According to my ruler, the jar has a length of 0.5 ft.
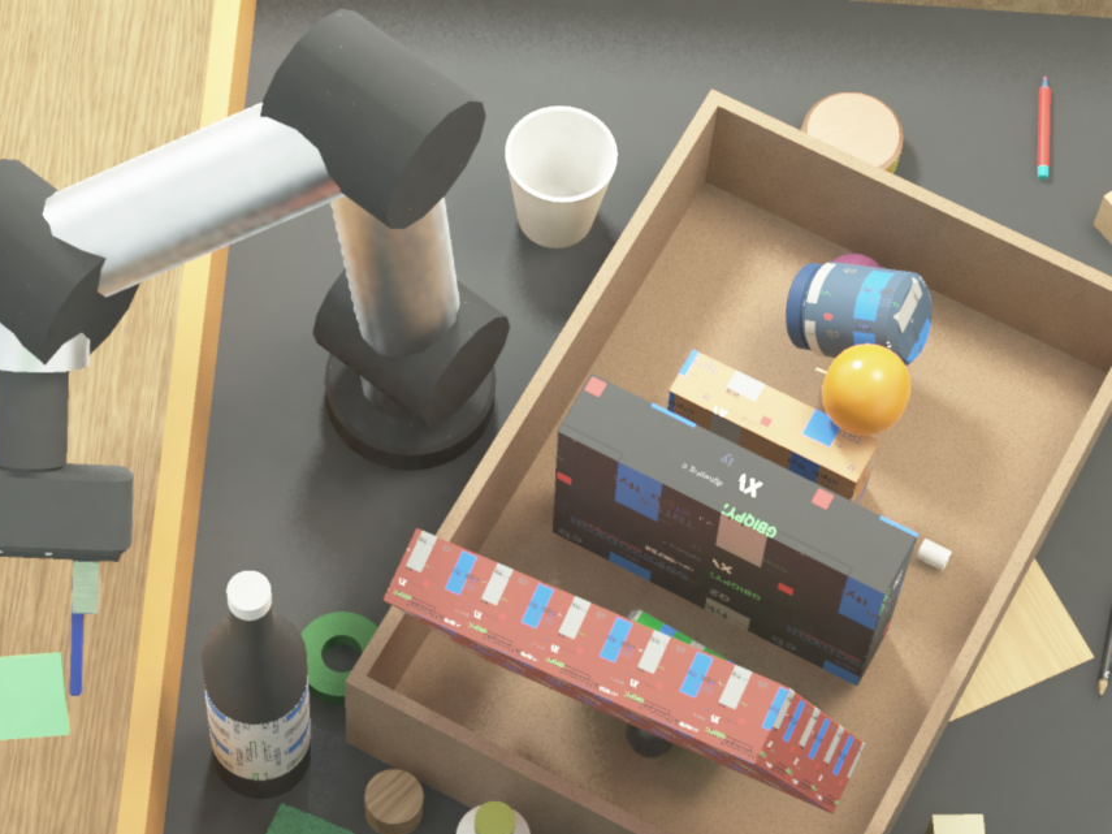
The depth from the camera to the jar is 11.4 ft.
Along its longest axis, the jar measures 0.5 ft.
